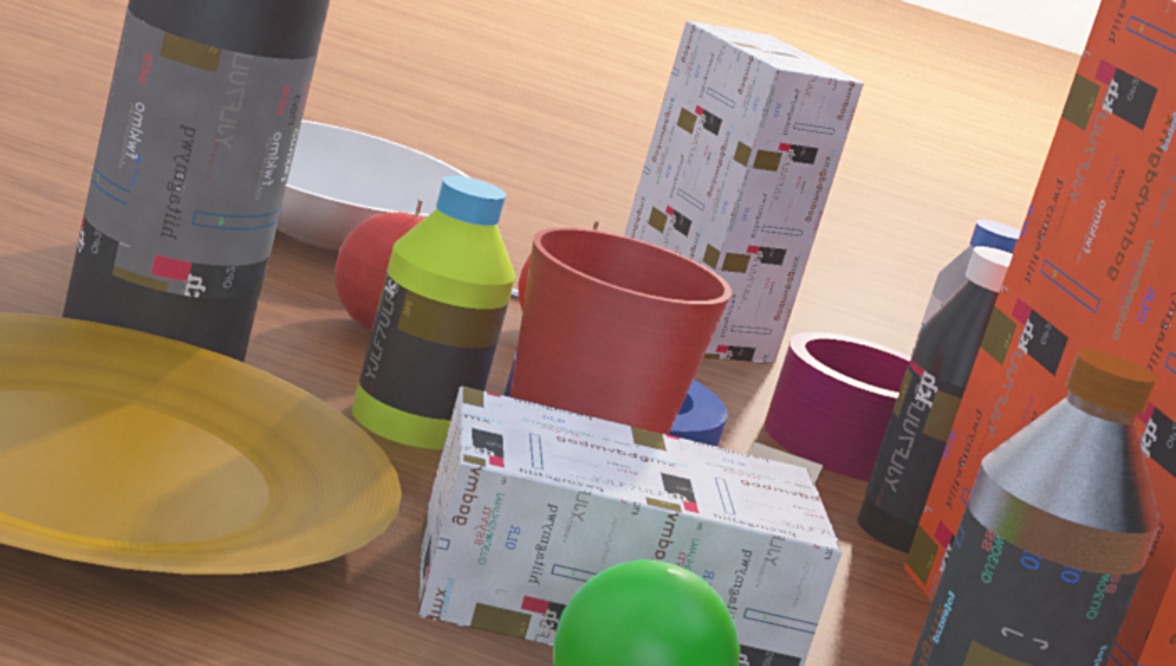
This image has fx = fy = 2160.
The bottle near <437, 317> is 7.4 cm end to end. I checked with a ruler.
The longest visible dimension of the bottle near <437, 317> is 7.4 cm.
